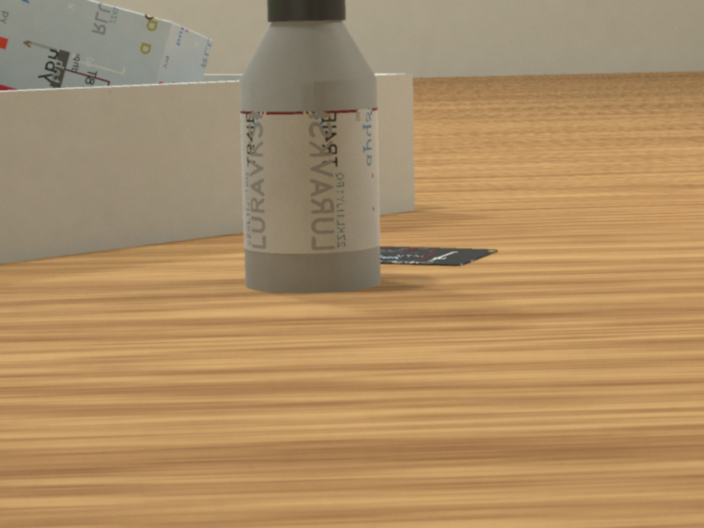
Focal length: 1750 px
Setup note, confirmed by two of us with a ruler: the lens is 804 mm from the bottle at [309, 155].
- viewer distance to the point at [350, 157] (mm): 810
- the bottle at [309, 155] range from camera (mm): 804
